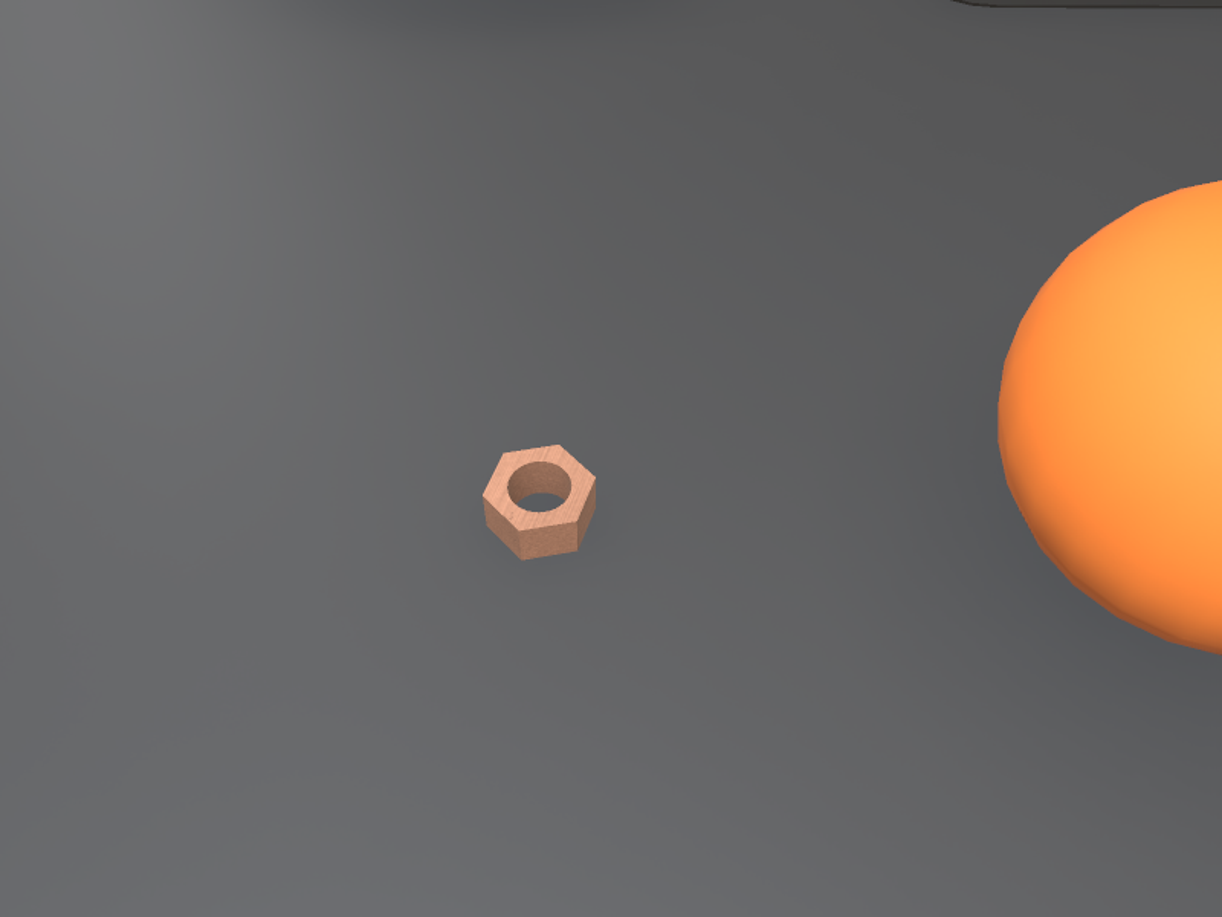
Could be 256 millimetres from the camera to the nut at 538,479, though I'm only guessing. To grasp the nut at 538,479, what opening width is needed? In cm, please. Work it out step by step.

Distance: about 21.9 cm
Edge pixels: (484, 511), (594, 493)
Size in pixels = sqrt((594 - 484)^2 + (511 - 493)^2) = 111 px
Focal length: about 1140 px
Physical size = distance * size in pixels / focal length = 21.9 * 111 / 1140 = 2.1 cm
